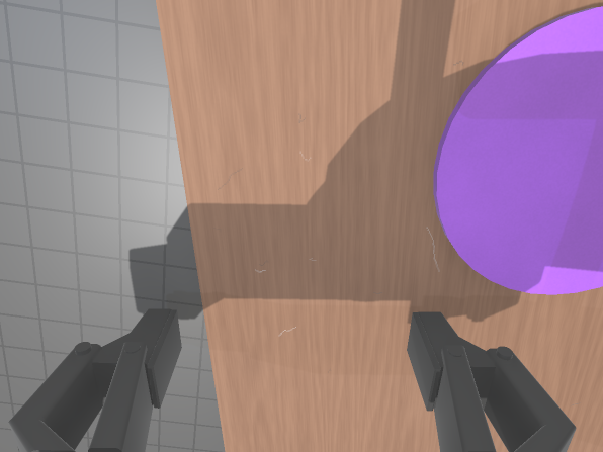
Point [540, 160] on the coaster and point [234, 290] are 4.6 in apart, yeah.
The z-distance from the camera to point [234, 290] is 6.5 in.
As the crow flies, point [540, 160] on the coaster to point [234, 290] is 4.6 in.
